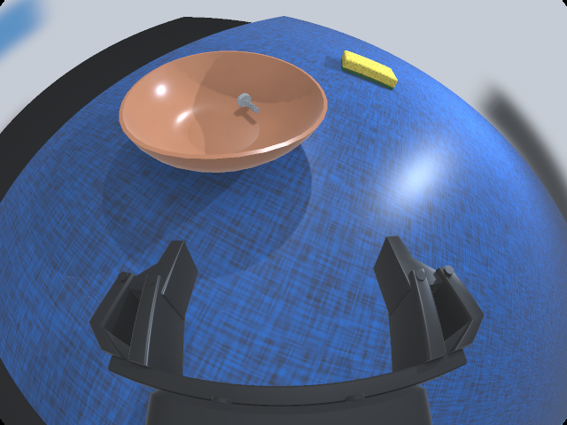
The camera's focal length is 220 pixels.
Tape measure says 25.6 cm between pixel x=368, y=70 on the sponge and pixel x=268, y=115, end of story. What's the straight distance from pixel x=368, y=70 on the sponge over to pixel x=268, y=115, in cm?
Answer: 25.6 cm
